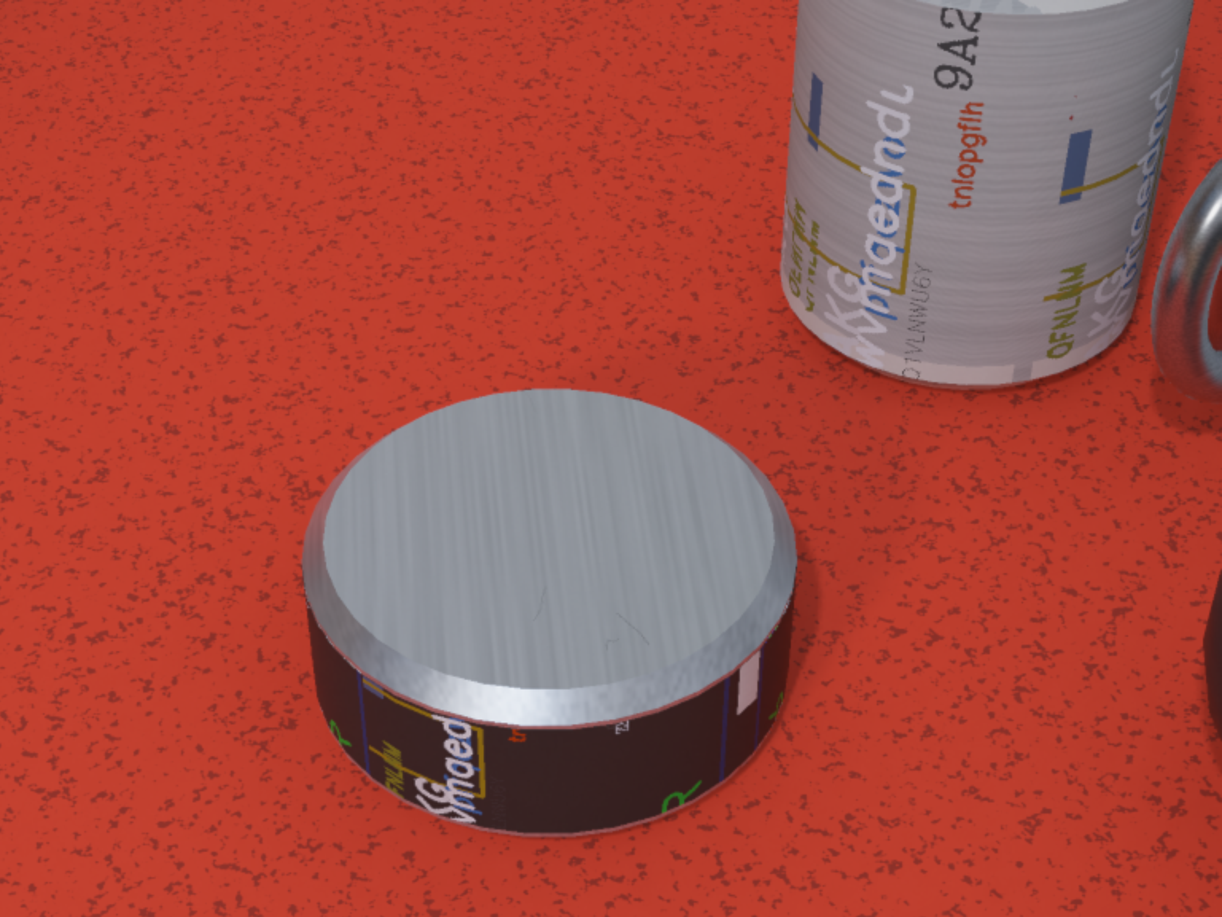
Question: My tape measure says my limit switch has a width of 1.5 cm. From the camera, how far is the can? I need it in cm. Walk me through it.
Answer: Real size ~ 8.1 cm
Edges: (307, 613), (793, 613)
Size in the image = 793 - 307 = 486 px
Focal length ~ 2320 px
Distance from the camera = focal length * real size / size in the image = 2320 * 8.1 / 486 = 38.7 cm
